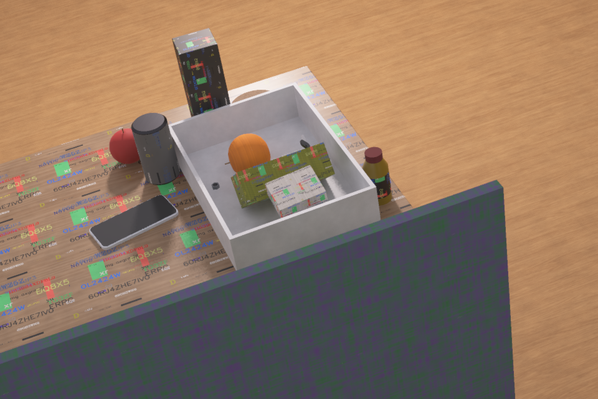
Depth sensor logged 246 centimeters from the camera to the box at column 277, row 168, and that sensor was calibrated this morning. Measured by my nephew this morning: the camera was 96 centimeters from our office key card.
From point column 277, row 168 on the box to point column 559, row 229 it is 146 centimeters.
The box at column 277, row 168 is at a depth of 246 centimeters.
